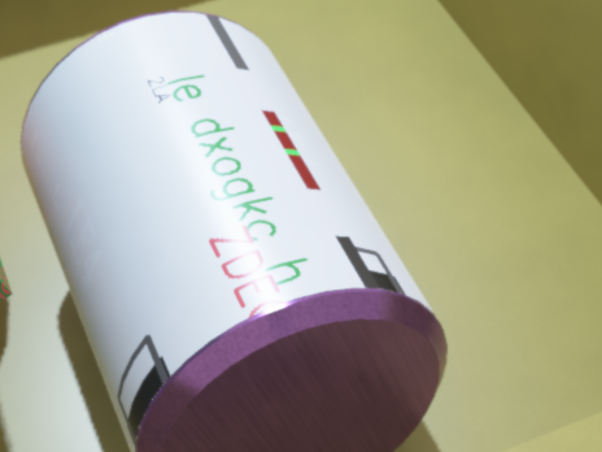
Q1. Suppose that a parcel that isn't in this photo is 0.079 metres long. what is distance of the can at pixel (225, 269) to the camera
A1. 0.256 metres.

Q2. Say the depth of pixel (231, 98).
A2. 0.294 metres.

